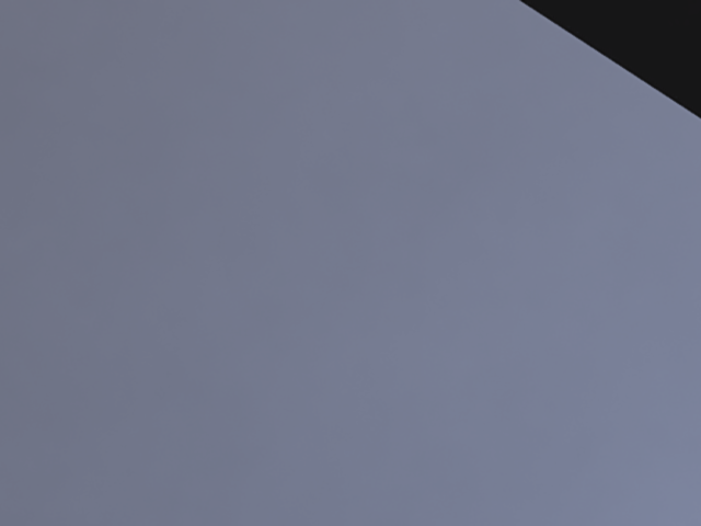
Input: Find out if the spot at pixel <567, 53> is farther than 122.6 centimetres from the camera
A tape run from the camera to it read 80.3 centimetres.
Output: no
